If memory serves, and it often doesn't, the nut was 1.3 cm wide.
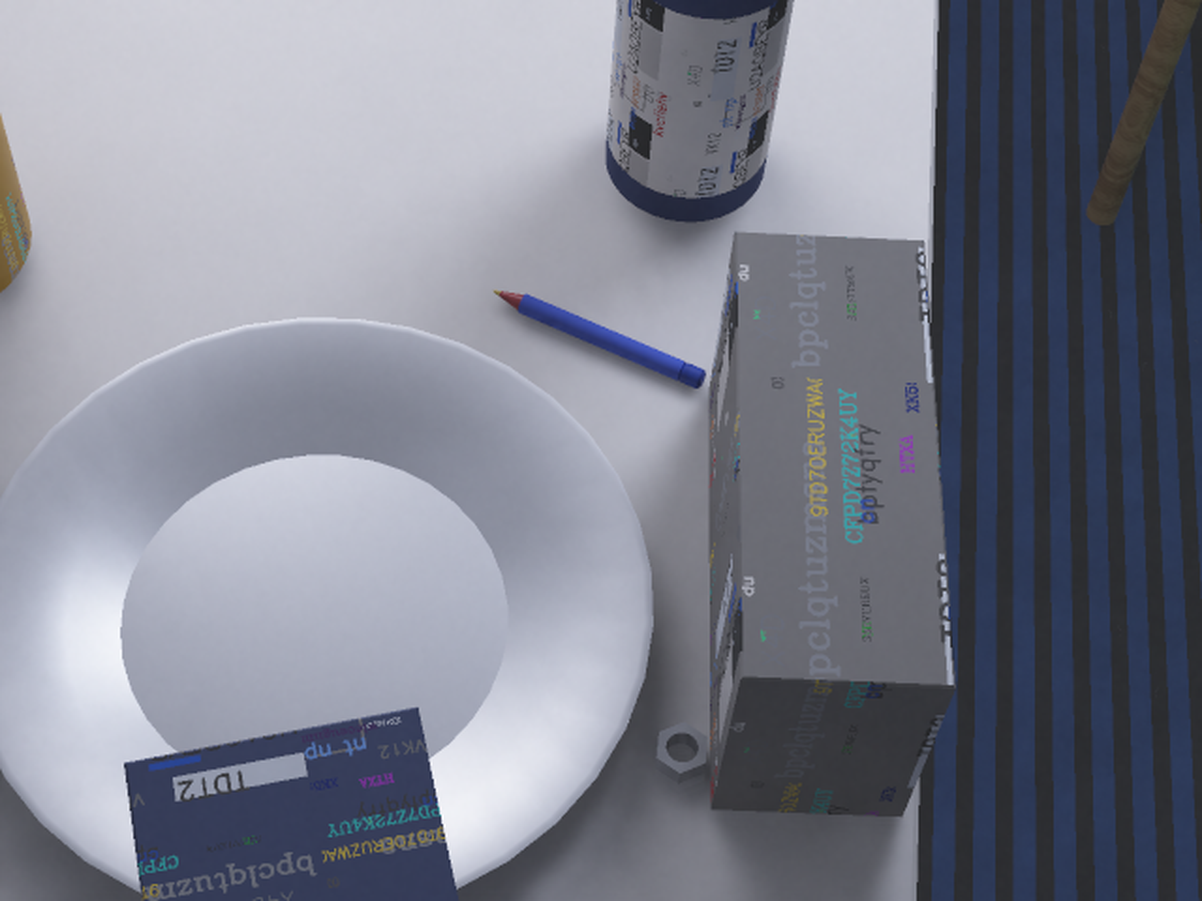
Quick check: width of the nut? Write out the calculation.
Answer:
Distance from the camera: about 72.5 cm
Opposite edges: (658, 750), (705, 754)
Size in the image = sqrt((705 - 658)^2 + (754 - 750)^2) = 47 px
Focal length: about 2220 px
Physical size = distance from the camera * size in the image / focal length = 72.5 * 47 / 2220 = 1.5 cm
